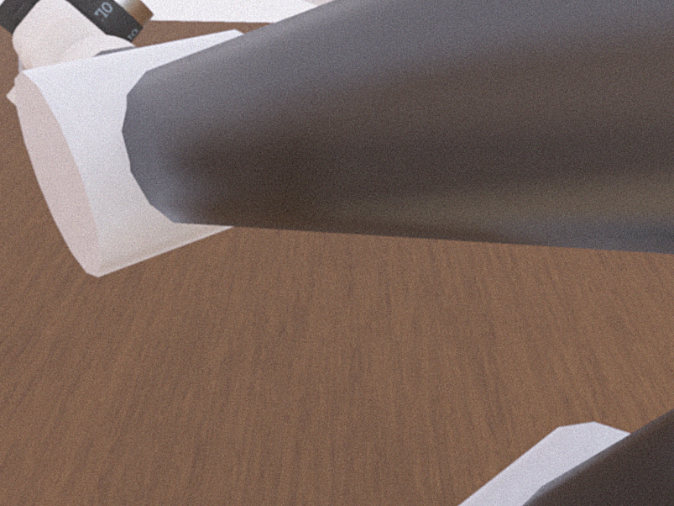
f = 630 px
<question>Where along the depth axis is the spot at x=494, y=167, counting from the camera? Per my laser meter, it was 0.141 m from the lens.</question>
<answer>It's 0.141 m away.</answer>
